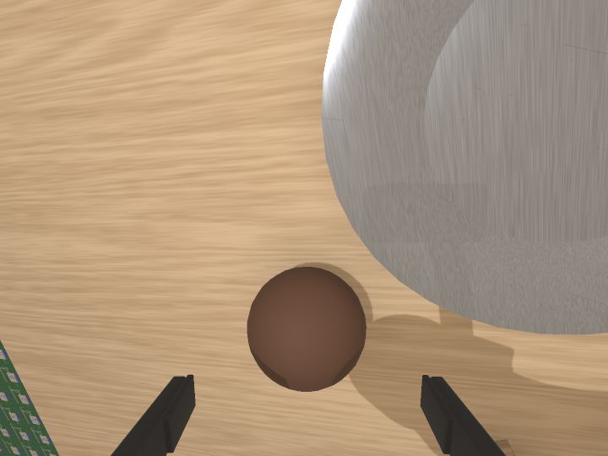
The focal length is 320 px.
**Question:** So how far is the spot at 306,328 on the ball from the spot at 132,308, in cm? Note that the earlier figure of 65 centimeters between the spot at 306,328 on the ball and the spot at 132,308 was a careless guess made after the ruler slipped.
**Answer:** 17 centimeters

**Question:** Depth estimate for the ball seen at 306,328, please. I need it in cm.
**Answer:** 15 centimeters

